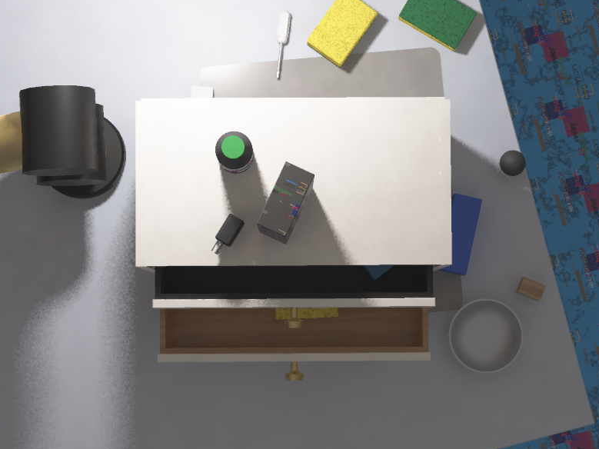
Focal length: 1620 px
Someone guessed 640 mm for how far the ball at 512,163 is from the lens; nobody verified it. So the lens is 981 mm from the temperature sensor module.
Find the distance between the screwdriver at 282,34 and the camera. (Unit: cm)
250 centimeters

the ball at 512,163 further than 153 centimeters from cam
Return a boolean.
True

